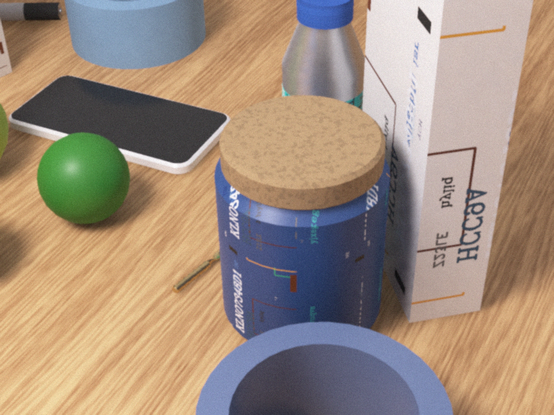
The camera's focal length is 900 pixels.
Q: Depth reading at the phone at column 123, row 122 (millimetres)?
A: 604 millimetres
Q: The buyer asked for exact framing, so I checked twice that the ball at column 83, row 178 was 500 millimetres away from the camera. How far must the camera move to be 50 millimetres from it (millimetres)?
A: 450 millimetres
